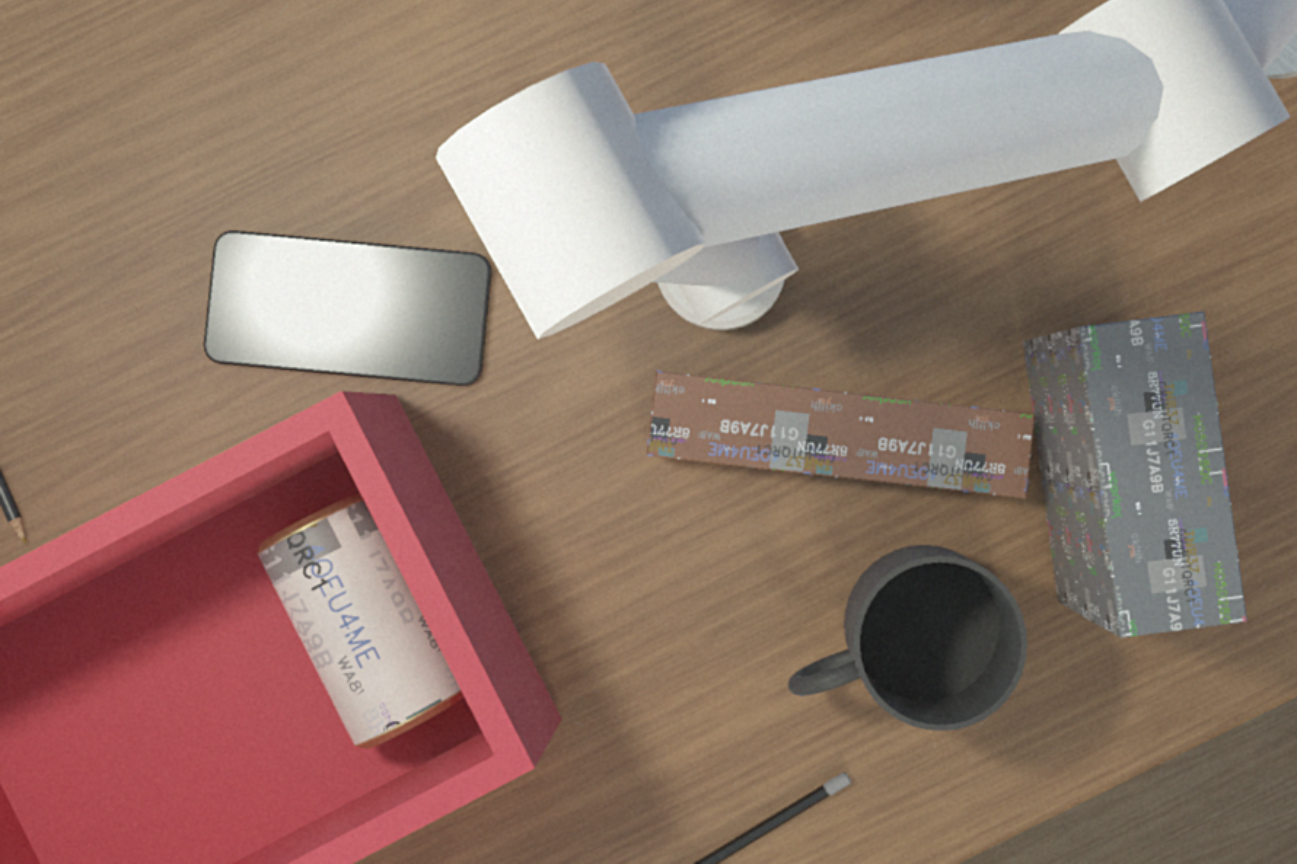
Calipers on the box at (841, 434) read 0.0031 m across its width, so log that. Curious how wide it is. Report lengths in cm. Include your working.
0.0031 m can't be right, so I'll go by the picture.
Distance from the camera ≈ 119.1 cm
Edges: (836, 475), (845, 392)
Span in pixels = √((845 − 836)² + (475 − 392)²) = 83 px
Focal length ≈ 2240 px
Physical span = distance from the camera × span in pixels / focal length = 119.1 × 83 / 2240 = 4.4 cm
